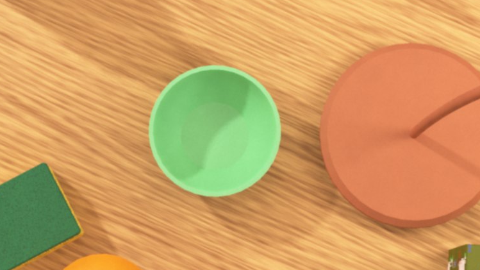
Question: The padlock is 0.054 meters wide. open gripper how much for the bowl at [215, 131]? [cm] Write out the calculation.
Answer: Depth ≈ 114.9 cm
Endpoints: (148, 130), (280, 130)
Size in pixels = 280 − 148 = 132 px
Focal length ≈ 1580 px
Real size = depth × size in pixels / focal length = 114.9 × 132 / 1580 = 9.6 cm
